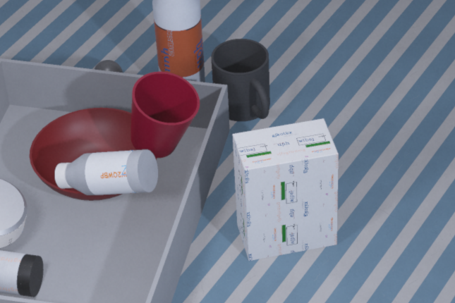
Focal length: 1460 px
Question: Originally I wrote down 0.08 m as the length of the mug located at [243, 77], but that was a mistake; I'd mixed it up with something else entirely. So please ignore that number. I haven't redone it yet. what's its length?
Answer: approx. 0.11 m

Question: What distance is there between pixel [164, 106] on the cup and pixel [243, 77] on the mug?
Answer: approx. 0.12 m

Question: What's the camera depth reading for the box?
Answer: approx. 1.66 m

